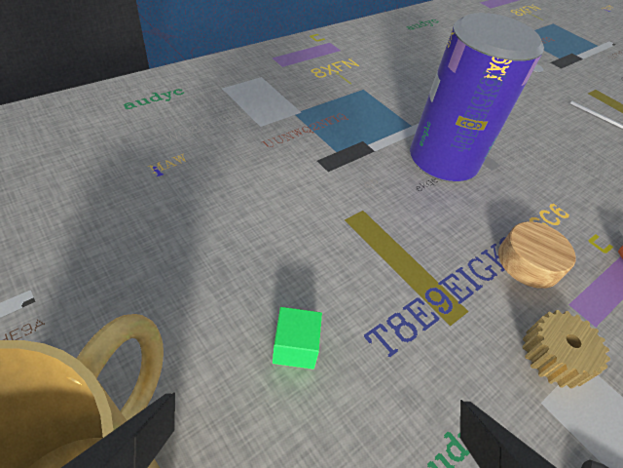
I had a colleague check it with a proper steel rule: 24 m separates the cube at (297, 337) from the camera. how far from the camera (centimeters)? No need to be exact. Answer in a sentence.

That 24 m doesn't fit this picture. I'd estimate 24 cm.

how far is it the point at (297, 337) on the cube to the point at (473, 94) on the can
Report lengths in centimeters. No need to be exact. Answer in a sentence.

They're about 22 cm apart.

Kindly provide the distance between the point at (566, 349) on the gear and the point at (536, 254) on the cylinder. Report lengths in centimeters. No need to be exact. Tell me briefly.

Somewhere around 7 cm.

